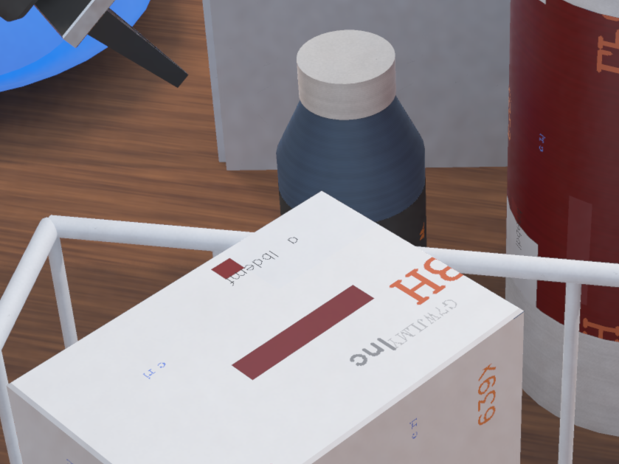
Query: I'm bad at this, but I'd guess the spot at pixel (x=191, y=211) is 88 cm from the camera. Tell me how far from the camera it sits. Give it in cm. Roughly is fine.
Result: 69 cm
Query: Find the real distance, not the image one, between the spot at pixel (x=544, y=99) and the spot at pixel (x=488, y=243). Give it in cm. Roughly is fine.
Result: 15 cm
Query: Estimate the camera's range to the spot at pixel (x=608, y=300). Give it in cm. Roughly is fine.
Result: 55 cm
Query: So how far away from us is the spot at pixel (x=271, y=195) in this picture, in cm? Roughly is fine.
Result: 69 cm
